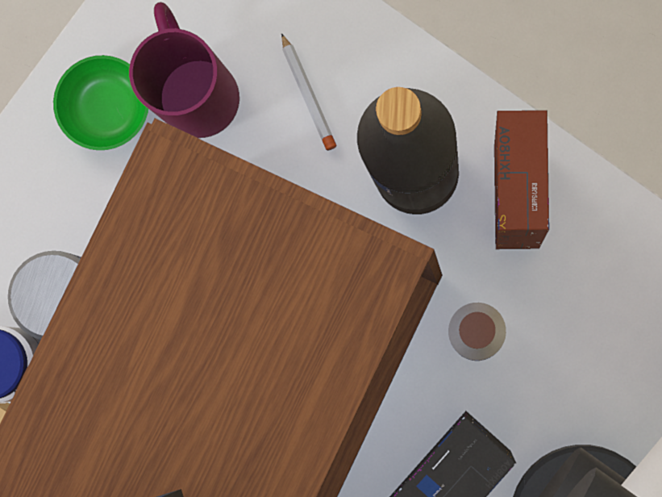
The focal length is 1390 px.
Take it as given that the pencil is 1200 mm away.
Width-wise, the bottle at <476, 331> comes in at 46 mm.
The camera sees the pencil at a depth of 1200 mm.
